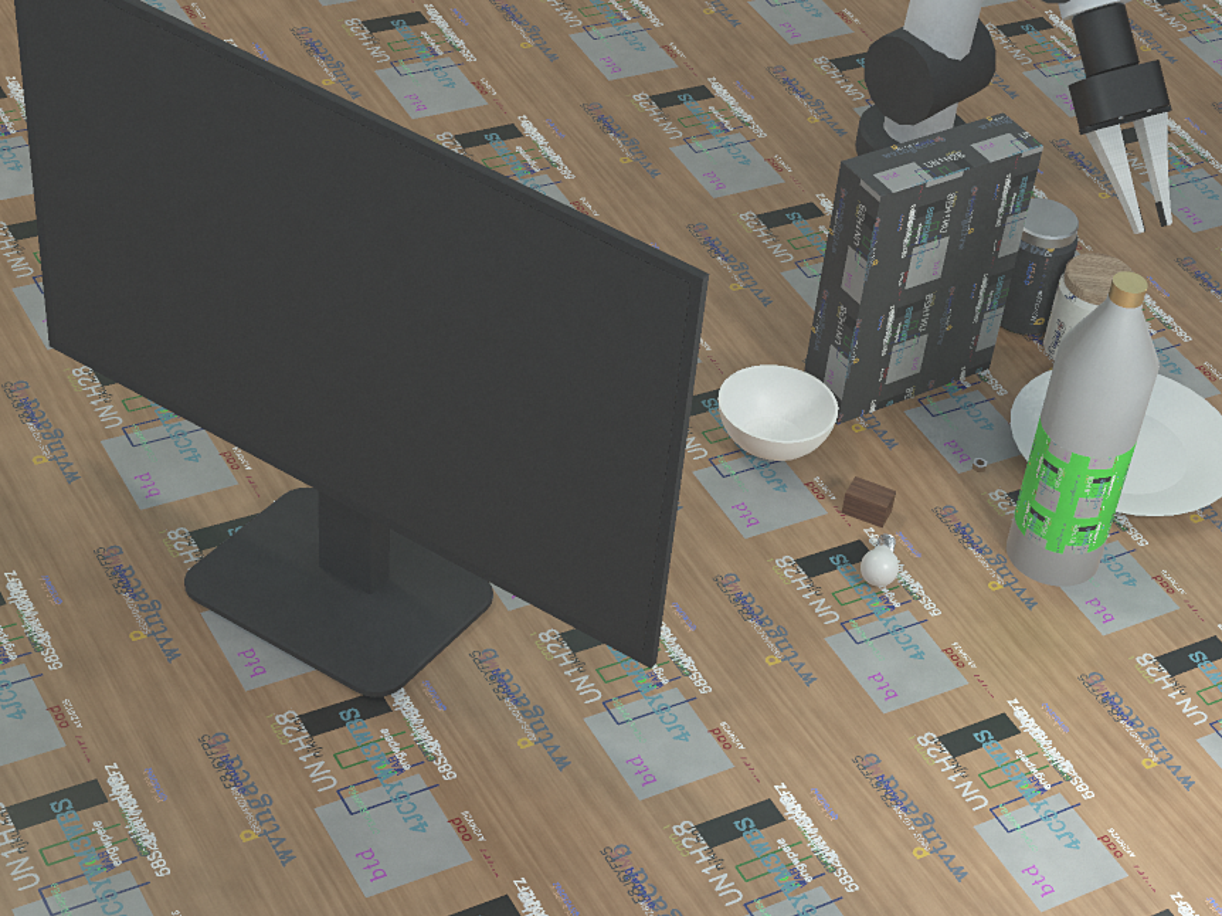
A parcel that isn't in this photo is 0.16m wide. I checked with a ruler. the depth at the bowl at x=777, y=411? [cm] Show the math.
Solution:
Physical size ≈ 11.0 cm
Opposite edges: (720, 412), (837, 412)
Size in pixels = 837 - 720 = 117 px
Focal length ≈ 2420 px
Distance from the camera = focal length * physical size / size in pixels = 2420 * 11.0 / 117 = 227.5 cm
